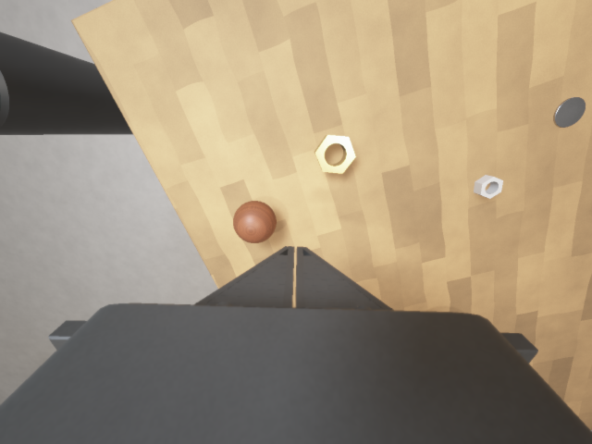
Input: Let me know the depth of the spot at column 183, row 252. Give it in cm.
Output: About 130.8 centimeters
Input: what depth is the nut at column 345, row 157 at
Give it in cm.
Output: About 20.2 centimeters
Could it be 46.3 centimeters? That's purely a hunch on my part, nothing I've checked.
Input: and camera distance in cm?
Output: About 20.2 centimeters
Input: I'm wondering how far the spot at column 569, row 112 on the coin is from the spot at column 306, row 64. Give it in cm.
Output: About 23.9 centimeters
